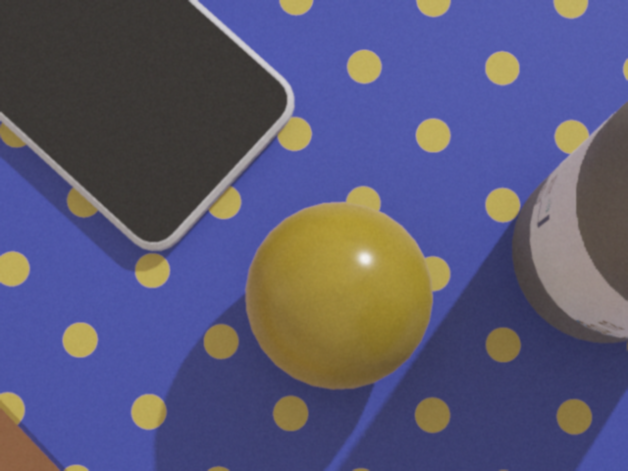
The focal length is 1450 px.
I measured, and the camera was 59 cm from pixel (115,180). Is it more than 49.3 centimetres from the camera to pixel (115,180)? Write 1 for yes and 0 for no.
1
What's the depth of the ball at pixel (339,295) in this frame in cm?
52.3 centimetres
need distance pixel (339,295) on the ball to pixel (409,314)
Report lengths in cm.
3 centimetres
